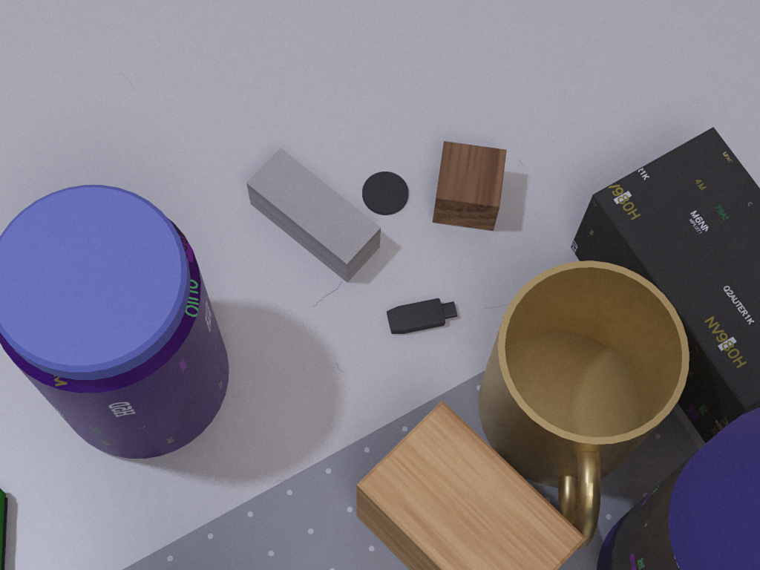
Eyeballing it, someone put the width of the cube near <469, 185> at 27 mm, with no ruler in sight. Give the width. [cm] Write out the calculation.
Distance ≈ 64.5 cm
Endpoints: (438, 181), (501, 190)
Apparent size = √((501 - 438)² + (190 - 181)²) = 64 px
Focal length ≈ 1290 px
Actual size = distance · apparent size / focal length = 64.5 · 64 / 1290 = 3.2 cm
